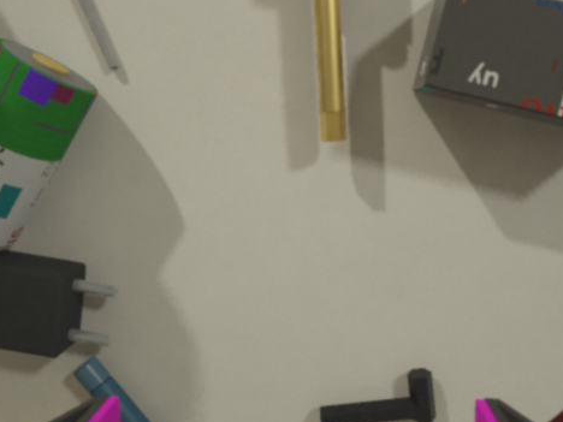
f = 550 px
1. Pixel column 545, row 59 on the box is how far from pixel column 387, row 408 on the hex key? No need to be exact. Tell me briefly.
~13 centimetres
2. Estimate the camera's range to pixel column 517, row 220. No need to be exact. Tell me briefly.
Looks like 20 centimetres.
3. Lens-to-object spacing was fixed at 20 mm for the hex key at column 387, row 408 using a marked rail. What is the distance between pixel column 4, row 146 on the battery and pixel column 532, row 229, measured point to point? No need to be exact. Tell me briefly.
Around 18 centimetres, point to point.
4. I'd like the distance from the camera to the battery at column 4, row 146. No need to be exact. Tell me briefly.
Depth: 18 centimetres.
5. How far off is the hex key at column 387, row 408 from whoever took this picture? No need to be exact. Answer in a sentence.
20 mm can't be right. It looks like about 20 centimetres.
